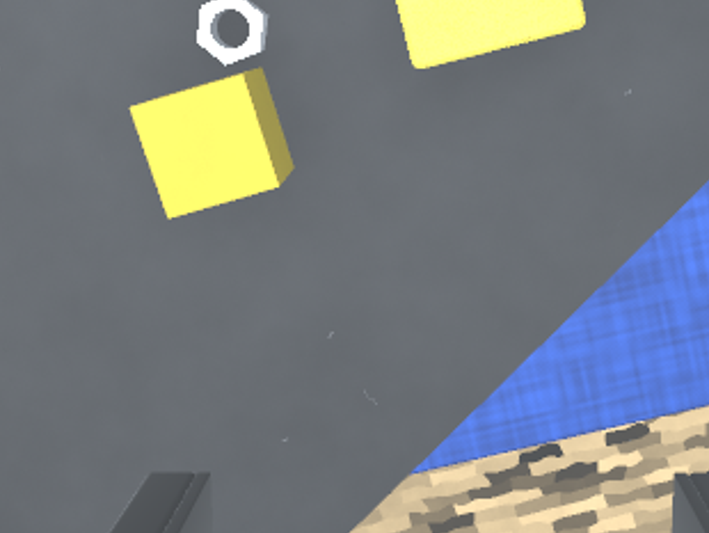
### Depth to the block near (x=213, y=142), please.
36.9 centimeters

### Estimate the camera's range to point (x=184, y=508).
11.3 centimeters

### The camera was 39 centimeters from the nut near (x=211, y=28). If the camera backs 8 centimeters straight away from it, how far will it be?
47 centimeters

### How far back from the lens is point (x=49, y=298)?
43.7 centimeters

